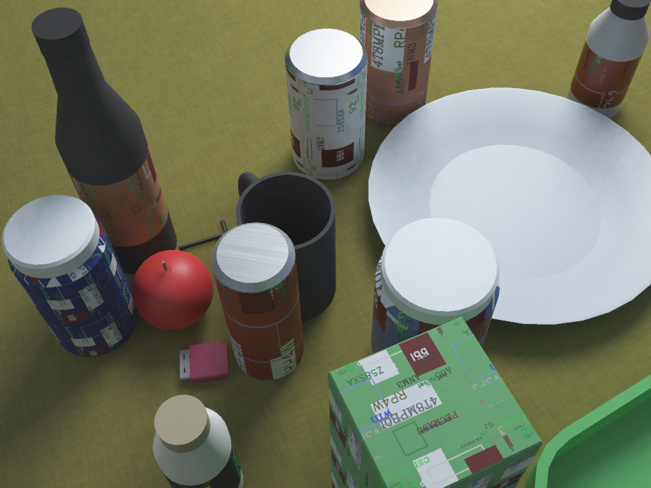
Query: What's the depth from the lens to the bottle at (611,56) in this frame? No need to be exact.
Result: 26 in
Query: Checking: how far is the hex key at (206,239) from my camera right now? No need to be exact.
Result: 25 in
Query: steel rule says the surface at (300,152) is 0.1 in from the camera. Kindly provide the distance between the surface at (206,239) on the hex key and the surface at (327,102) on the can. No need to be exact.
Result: 6 in
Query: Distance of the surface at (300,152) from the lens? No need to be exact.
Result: Roughly 26 in. The 0.1 in figure must have the wrong number or unit.
